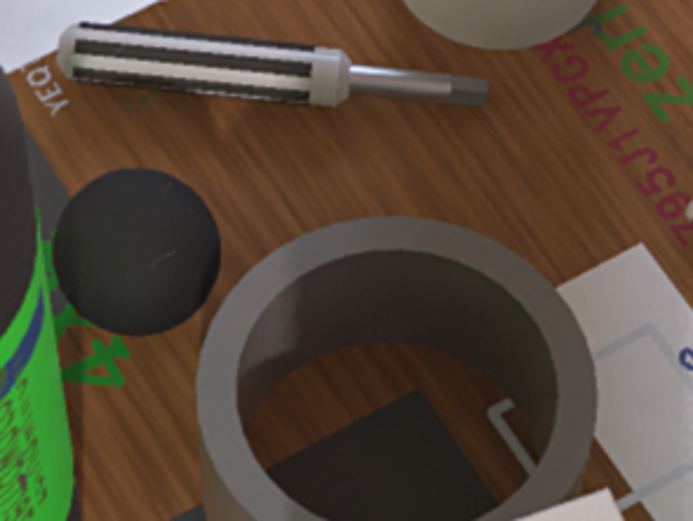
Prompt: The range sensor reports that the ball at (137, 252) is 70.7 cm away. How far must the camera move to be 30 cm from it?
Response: 40.7 cm

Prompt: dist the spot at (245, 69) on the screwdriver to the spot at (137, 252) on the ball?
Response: 8.4 cm

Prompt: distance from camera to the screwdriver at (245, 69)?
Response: 76.8 cm

